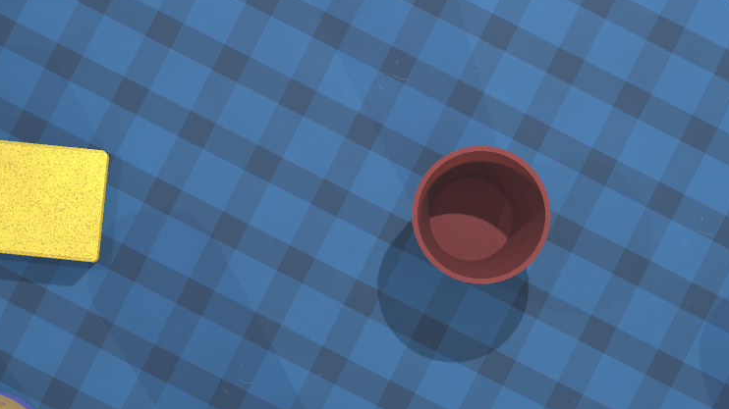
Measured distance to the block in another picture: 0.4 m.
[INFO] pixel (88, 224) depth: 1.59 m
